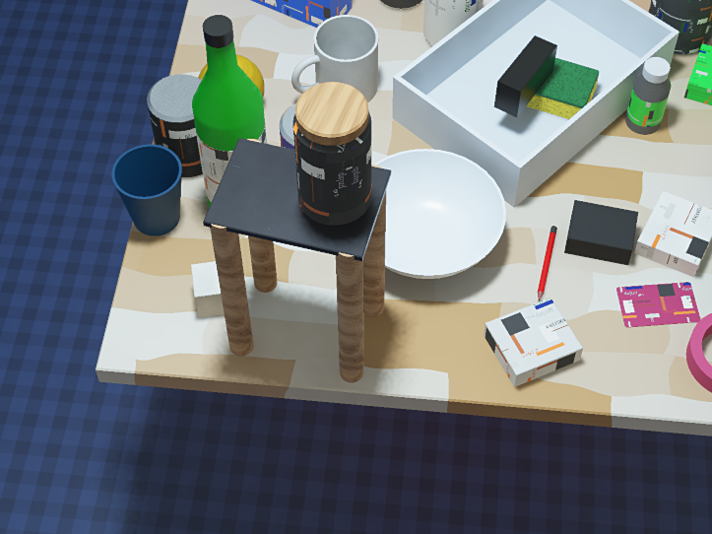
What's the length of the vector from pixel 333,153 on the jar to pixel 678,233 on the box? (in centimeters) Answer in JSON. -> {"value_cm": 52.6}
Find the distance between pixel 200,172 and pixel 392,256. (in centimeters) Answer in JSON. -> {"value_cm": 25.9}
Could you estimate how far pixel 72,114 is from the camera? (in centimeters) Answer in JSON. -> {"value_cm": 255.3}
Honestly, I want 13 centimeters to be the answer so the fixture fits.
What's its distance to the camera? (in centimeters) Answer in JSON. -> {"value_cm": 255.3}
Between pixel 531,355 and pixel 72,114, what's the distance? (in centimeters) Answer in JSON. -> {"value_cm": 139.4}
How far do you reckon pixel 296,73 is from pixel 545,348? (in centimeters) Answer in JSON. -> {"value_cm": 46.1}
